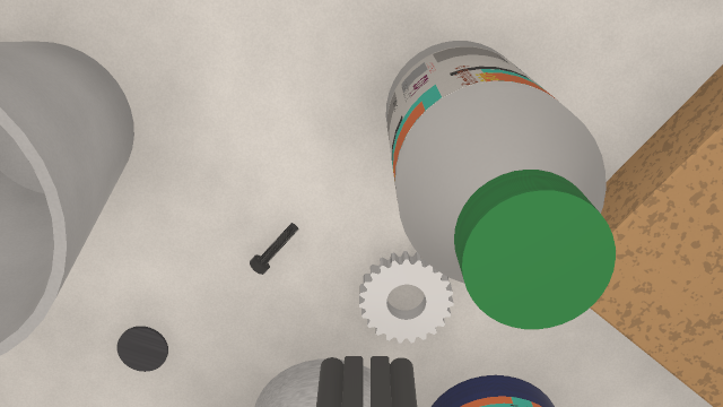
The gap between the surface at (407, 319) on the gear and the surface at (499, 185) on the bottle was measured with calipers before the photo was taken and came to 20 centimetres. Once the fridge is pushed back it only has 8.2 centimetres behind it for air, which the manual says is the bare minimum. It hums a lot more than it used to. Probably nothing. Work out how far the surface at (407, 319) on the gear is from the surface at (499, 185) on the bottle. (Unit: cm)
According to the information above, 20 centimetres.
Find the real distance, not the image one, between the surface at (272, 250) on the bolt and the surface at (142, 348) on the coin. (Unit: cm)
9.7 centimetres
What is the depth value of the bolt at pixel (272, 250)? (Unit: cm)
That's 36.7 centimetres.
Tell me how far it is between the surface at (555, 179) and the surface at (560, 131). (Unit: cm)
I get 3.1 centimetres.
